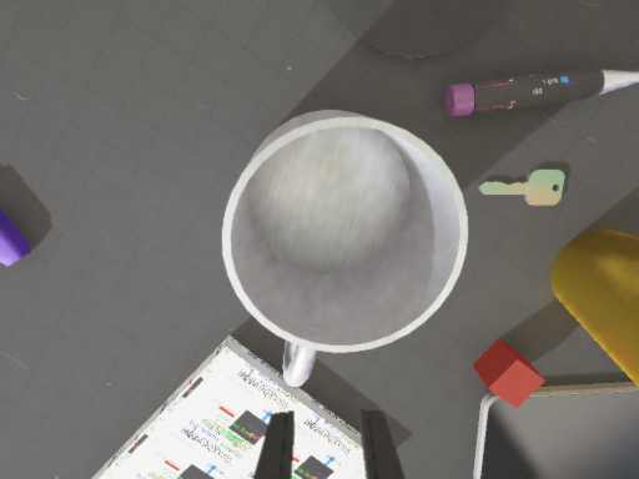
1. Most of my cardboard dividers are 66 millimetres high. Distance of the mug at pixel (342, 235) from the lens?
246 millimetres
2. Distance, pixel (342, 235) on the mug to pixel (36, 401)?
208 millimetres
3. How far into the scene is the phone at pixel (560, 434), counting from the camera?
291 millimetres
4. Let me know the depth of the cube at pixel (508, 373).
256 millimetres
